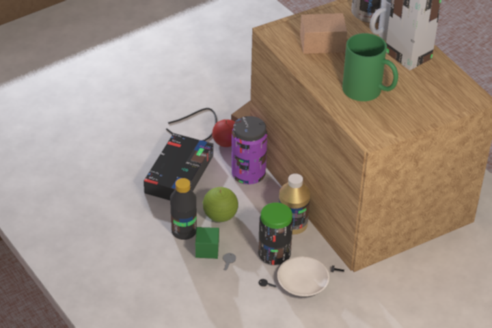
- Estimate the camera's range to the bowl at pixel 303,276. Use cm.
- Roughly 244cm.
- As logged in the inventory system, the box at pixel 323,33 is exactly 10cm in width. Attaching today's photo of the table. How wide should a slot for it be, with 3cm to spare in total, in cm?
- 13cm.
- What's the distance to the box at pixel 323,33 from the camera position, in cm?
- Roughly 254cm.
